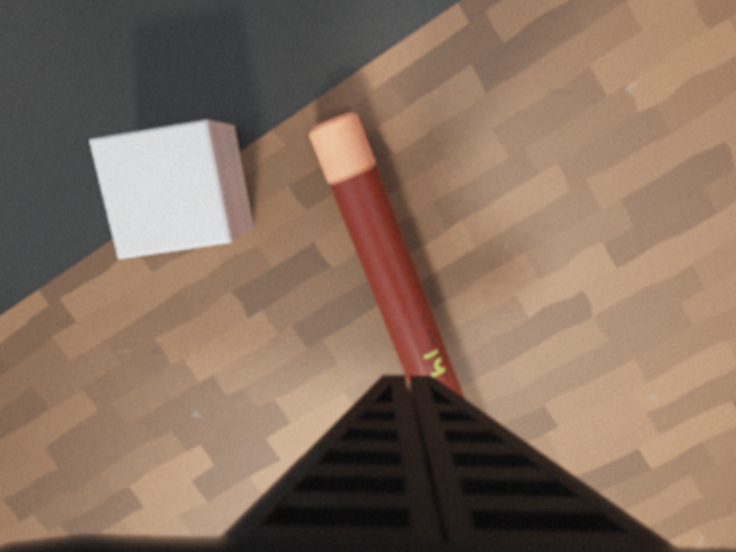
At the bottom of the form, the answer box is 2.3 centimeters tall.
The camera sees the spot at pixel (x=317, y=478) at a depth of 8 centimeters.
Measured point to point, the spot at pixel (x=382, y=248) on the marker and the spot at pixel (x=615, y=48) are 8 centimeters apart.
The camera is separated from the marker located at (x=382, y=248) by 15 centimeters.
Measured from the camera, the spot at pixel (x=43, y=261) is 17 centimeters away.
